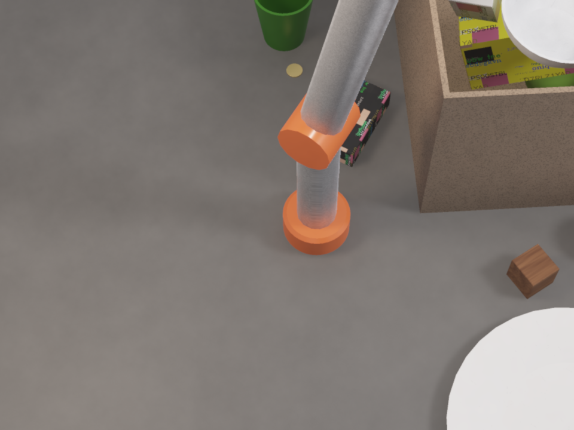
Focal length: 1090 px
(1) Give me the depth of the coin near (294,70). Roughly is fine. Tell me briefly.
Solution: 1.27 metres or so.
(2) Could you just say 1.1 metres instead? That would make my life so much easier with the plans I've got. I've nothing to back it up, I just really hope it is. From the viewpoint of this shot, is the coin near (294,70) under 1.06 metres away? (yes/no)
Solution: no
